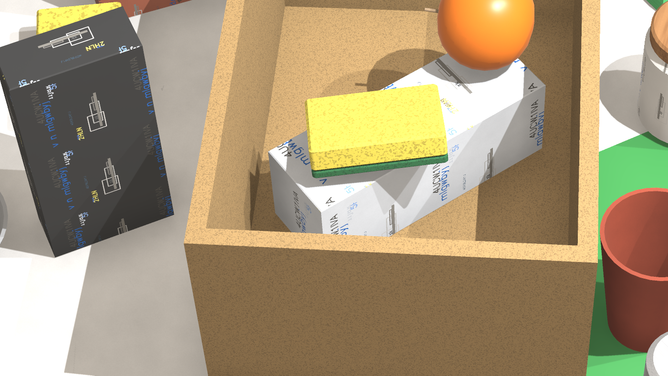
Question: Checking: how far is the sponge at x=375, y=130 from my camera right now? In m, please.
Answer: The camera is 1.32 m from the sponge at x=375, y=130.

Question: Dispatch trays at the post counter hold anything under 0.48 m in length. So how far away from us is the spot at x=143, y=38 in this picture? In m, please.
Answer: Close to 1.54 m.

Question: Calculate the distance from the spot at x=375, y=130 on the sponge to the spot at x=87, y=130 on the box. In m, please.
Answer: Straight line: 0.2 m.

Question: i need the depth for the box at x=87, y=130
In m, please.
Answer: The camera is 1.32 m from the box at x=87, y=130.

